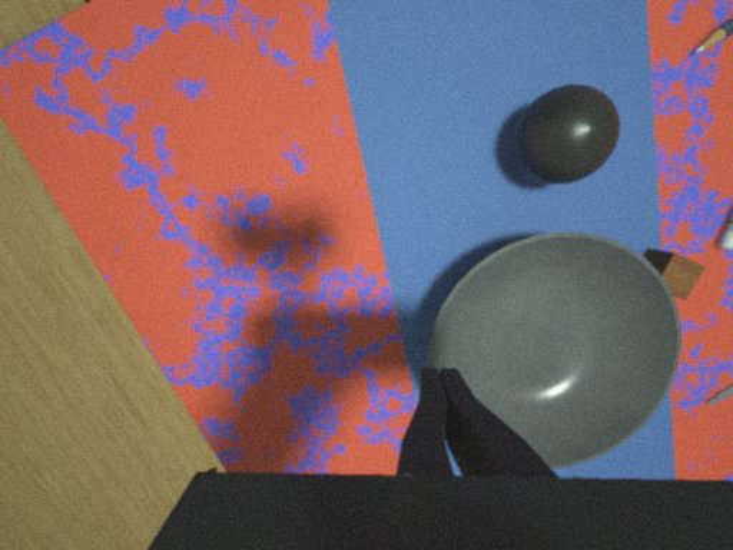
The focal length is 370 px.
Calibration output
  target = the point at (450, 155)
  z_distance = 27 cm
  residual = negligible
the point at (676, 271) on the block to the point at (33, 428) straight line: 162.9 cm
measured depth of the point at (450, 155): 27 cm
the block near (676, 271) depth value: 26.3 cm
